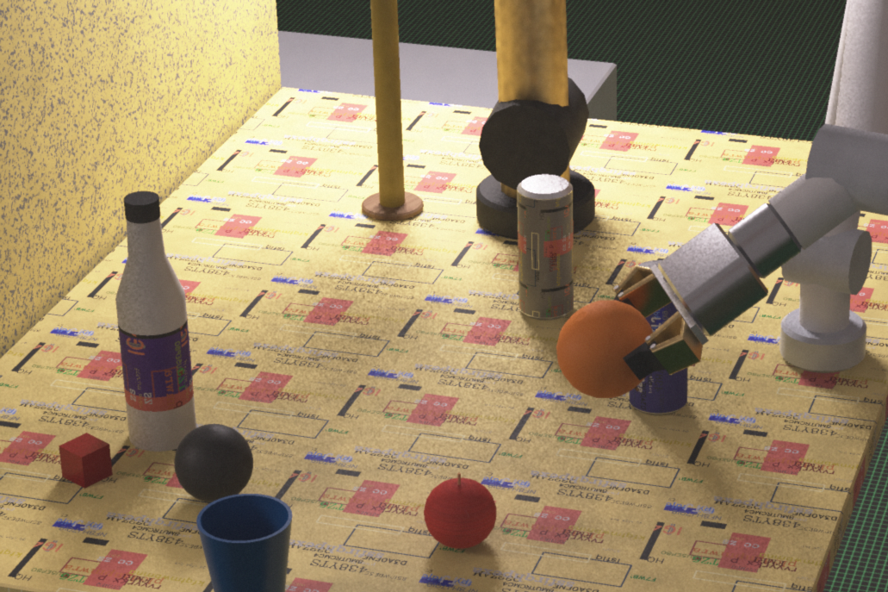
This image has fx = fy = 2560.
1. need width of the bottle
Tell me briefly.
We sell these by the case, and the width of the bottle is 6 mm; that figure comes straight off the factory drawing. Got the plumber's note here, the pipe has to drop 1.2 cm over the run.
Roughly 6 cm. The 6 mm figure must have the wrong number or unit.
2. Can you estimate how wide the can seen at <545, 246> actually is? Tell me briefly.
5 cm
